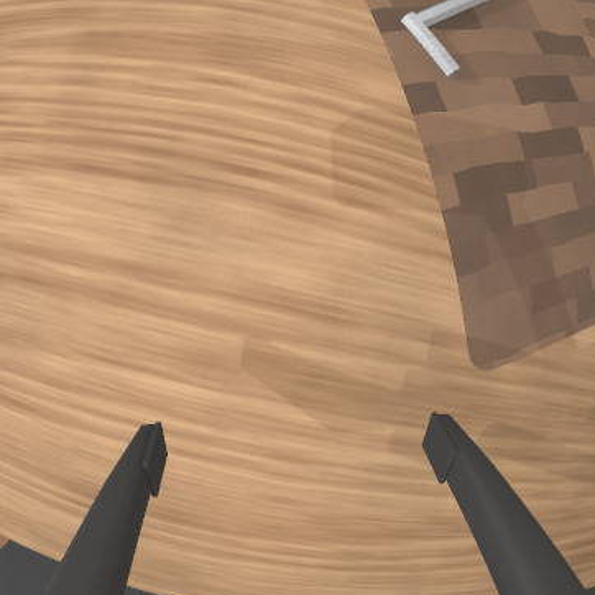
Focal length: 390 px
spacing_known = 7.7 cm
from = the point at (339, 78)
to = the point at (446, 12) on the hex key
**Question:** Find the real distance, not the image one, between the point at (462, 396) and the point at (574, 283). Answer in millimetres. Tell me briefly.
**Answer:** 94 millimetres

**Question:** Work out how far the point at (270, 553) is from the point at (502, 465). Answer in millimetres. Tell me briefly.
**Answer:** 140 millimetres

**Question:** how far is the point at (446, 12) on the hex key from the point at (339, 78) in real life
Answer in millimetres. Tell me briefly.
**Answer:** 77 millimetres

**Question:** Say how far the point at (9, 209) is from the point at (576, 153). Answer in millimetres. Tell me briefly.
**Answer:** Straight line: 317 millimetres.

